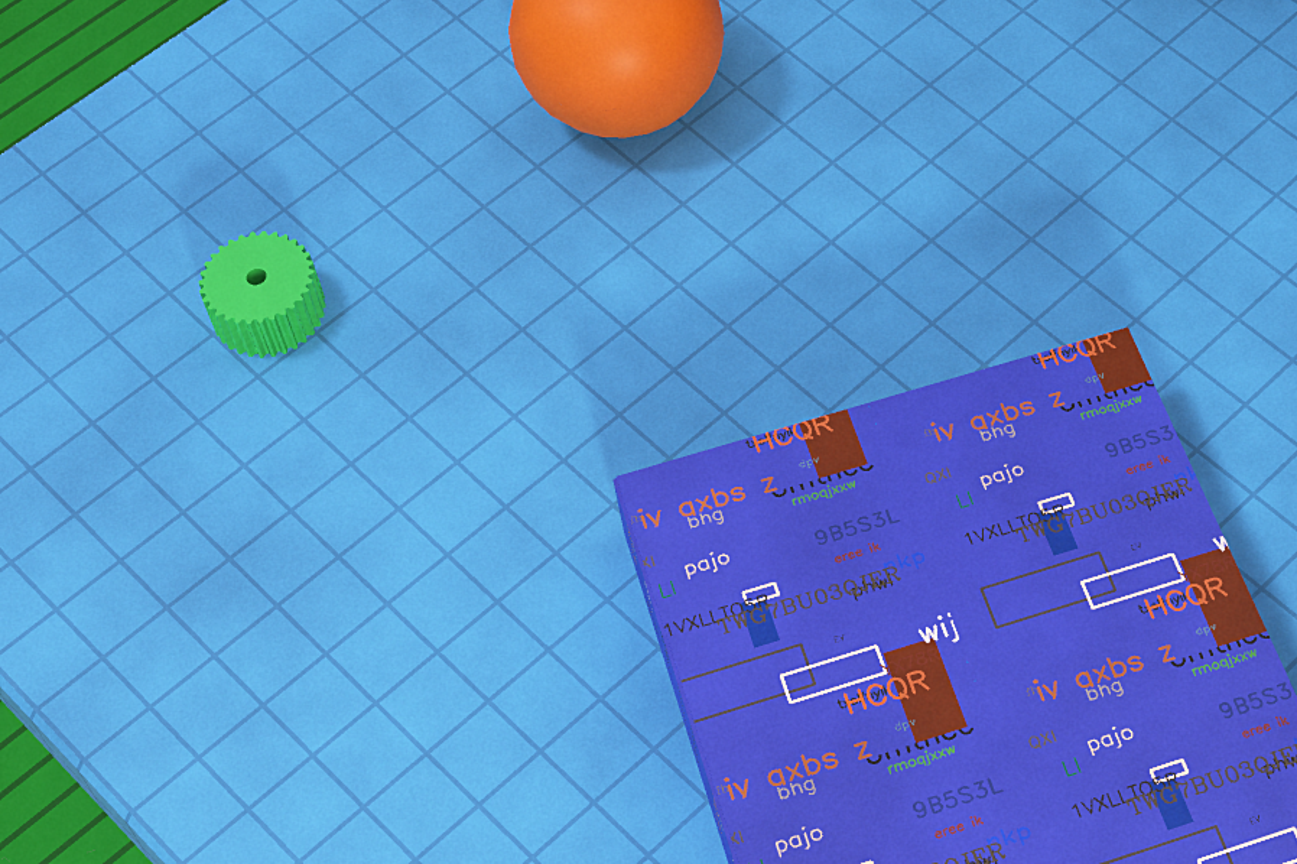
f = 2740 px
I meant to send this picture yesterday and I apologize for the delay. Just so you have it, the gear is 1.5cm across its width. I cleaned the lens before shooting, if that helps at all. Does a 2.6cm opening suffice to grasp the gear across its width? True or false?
True.

